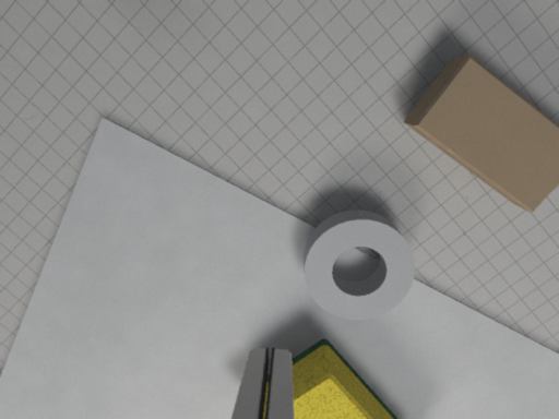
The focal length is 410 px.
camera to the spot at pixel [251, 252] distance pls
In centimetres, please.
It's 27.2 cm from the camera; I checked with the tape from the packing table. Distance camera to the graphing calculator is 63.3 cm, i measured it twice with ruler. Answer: 27.2 cm
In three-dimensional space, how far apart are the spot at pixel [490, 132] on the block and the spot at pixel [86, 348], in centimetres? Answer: roughly 30.4 cm
